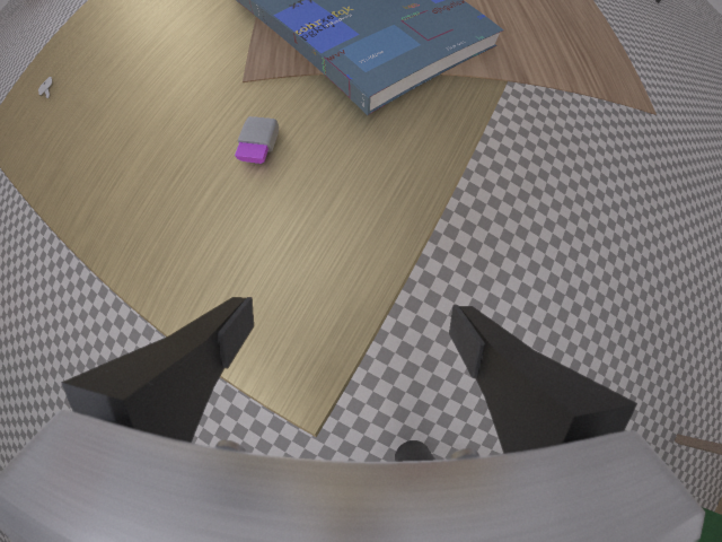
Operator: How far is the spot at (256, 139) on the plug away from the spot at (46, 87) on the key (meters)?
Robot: 0.348
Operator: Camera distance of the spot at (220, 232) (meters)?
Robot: 0.225
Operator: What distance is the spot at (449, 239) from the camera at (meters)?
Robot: 0.873
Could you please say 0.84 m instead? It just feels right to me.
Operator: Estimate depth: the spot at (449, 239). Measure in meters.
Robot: 0.873
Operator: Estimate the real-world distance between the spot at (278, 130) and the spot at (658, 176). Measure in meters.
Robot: 1.428
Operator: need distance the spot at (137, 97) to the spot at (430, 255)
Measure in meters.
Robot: 0.741
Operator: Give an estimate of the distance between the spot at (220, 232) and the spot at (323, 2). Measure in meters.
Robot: 0.223
